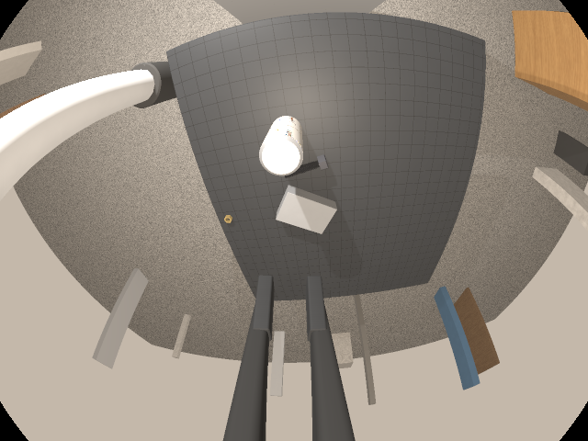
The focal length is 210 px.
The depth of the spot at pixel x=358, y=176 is 40.2 cm.
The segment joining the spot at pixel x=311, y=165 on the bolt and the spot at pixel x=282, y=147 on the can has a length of 14.4 cm.
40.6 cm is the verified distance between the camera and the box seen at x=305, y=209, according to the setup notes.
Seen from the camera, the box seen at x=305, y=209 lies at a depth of 40.6 cm.
